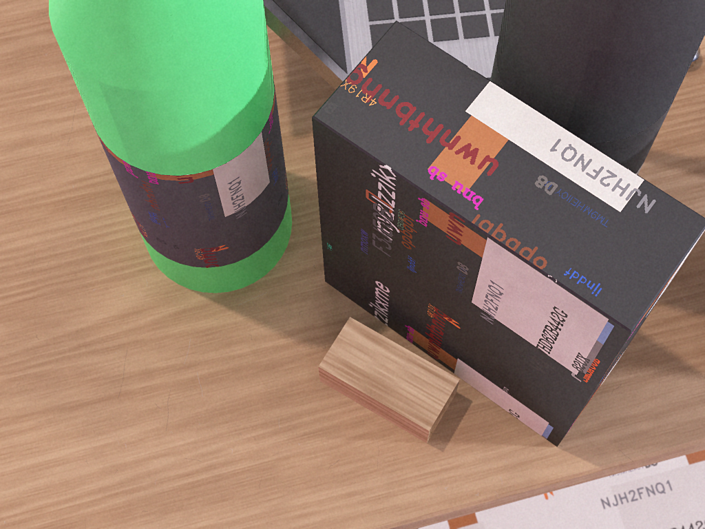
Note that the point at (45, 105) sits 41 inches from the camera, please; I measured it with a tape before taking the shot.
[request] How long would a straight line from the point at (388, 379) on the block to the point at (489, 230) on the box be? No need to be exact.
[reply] Approx. 10 inches.
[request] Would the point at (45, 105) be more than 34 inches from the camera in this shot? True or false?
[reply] True.
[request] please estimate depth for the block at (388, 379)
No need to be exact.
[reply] Approx. 36 inches.
